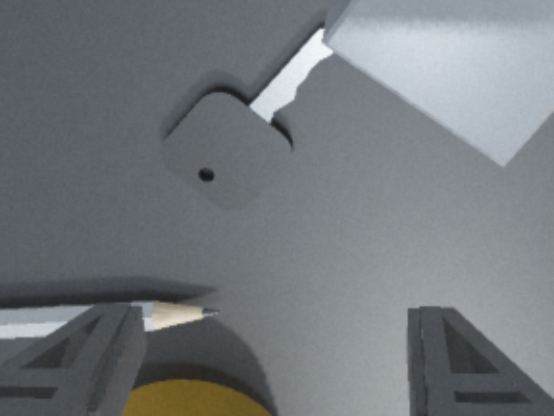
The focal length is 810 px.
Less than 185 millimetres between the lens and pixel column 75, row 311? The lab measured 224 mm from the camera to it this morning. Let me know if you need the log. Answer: Nope
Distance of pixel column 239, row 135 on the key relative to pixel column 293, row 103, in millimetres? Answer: 15
